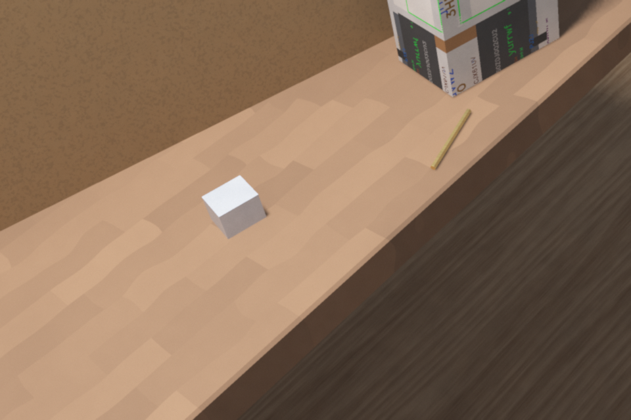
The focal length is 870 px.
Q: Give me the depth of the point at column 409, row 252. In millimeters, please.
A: 531
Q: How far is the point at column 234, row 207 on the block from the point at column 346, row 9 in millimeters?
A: 192
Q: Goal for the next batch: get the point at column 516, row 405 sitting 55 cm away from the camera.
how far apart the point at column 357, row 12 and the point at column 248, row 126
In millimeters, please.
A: 118
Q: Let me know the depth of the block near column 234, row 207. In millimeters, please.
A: 533
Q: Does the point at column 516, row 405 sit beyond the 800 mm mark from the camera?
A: Yep
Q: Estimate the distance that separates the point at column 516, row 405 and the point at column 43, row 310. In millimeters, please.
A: 761
